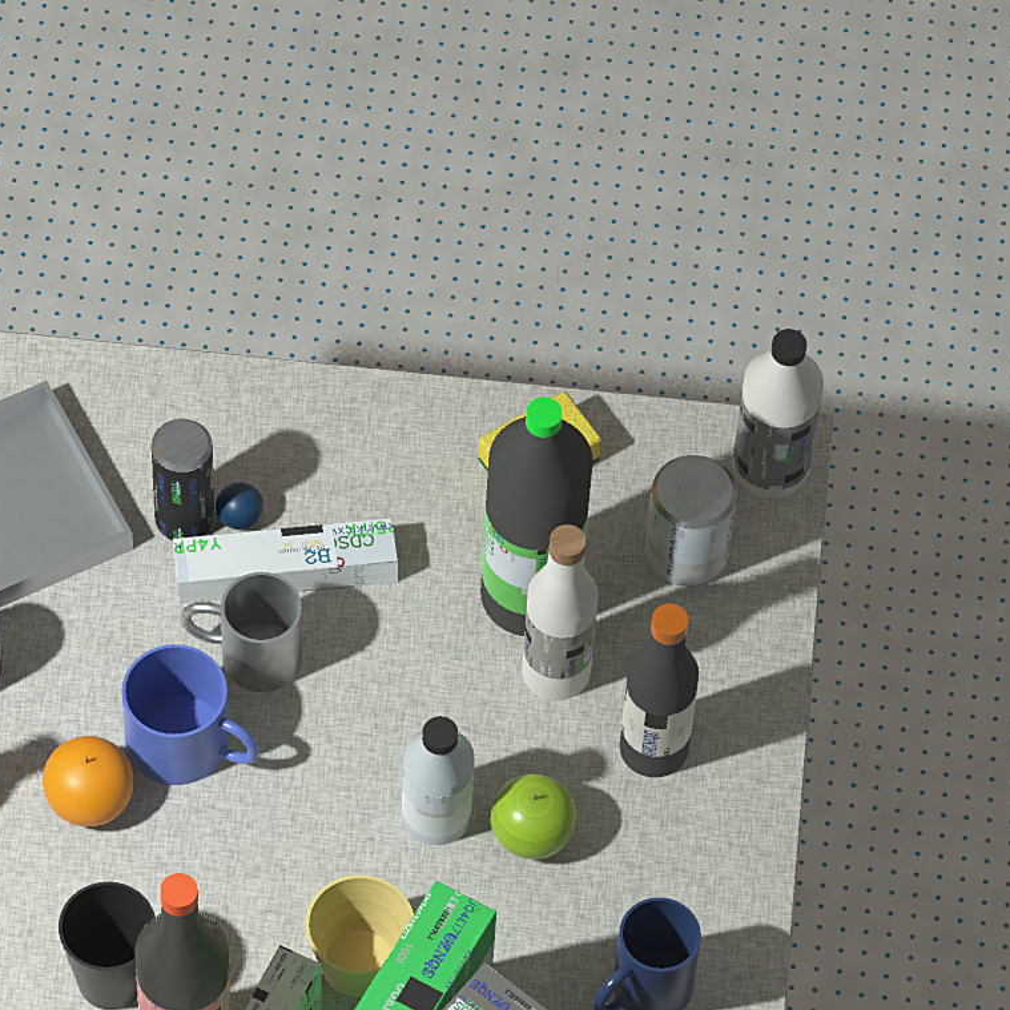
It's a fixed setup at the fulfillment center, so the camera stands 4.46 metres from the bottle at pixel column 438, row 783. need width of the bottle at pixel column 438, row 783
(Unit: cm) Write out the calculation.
Depth ≈ 446.0 cm (as stated)
Opposite edges: (404, 778), (473, 782)
Apparent span = √((473 - 404)² + (782 - 778)²) = 69 px
Focal length ≈ 5310 px
Physical span = depth × apparent span / focal length = 446.0 × 69 / 5310 = 5.8 cm
